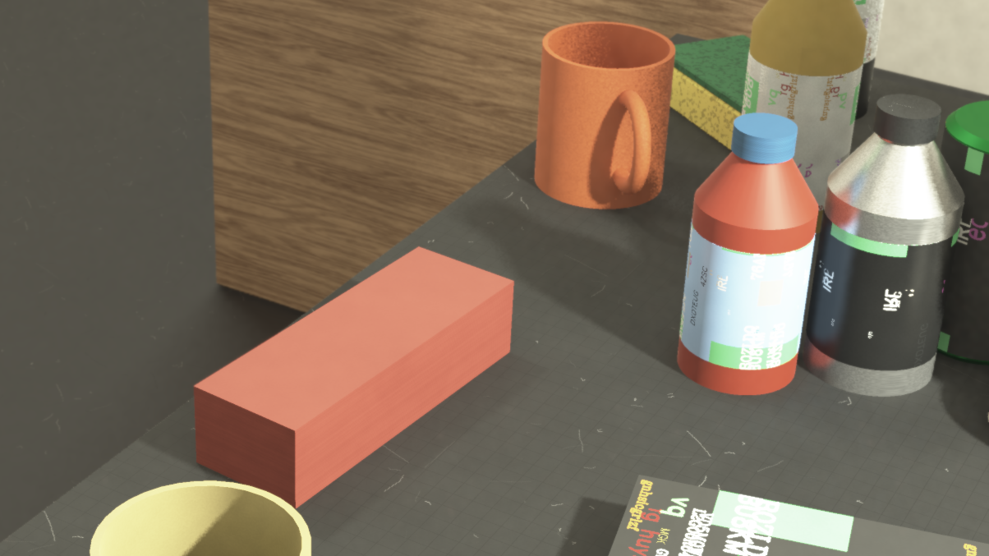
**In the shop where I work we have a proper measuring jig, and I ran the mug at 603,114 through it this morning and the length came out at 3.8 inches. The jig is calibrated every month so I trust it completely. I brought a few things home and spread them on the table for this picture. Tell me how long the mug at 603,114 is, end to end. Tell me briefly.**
3.8 inches, as you mentioned.

